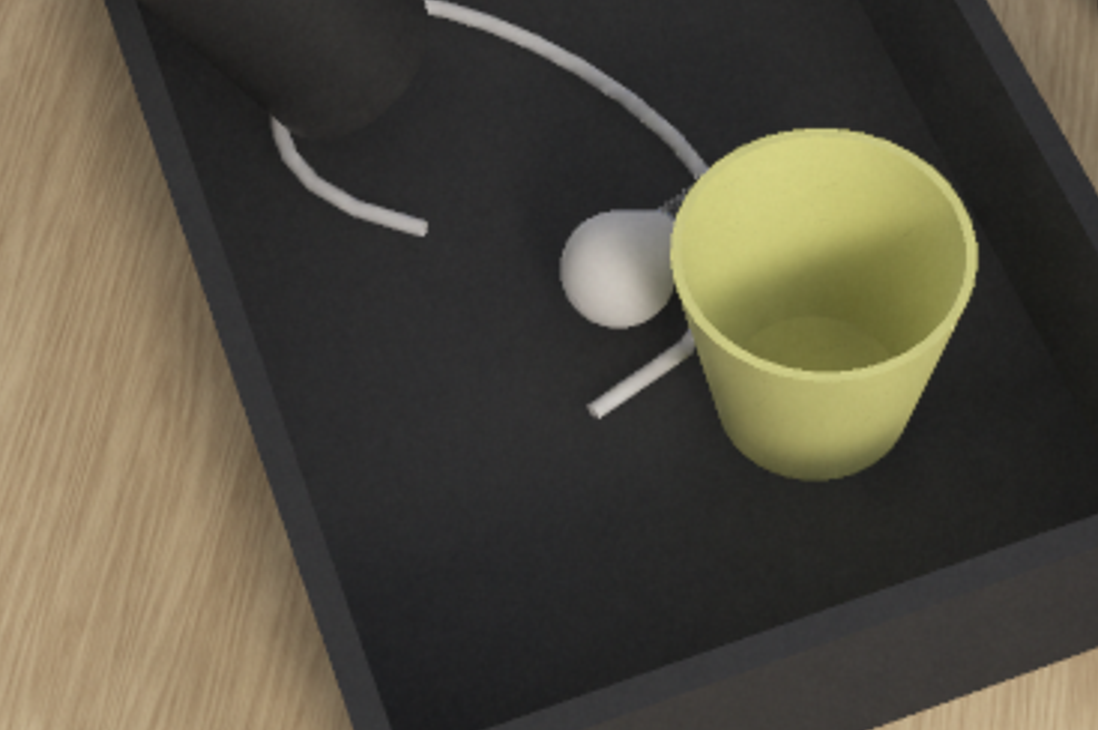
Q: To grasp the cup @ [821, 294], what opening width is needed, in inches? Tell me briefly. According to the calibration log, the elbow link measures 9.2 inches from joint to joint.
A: Around 3.5 inches across.
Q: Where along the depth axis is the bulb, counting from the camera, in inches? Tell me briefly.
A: About 28 inches.
